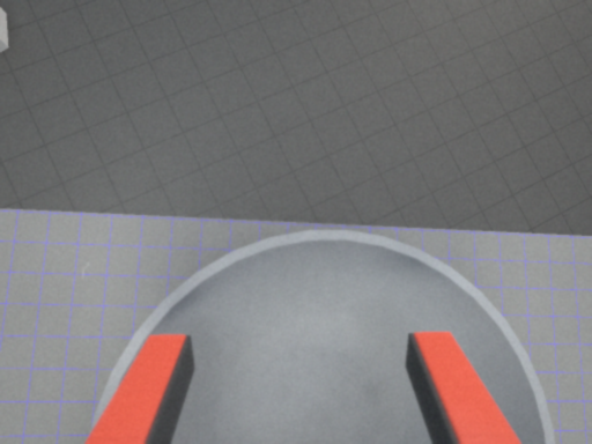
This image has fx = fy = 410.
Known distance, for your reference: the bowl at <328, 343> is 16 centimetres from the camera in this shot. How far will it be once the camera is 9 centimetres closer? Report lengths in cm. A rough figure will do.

7 centimetres.

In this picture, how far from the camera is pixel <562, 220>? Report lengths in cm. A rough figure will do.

Around 18 centimetres.

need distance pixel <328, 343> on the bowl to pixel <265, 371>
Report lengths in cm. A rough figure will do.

Around 3 centimetres.

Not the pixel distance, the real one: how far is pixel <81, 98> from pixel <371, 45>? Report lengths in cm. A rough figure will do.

Around 13 centimetres.

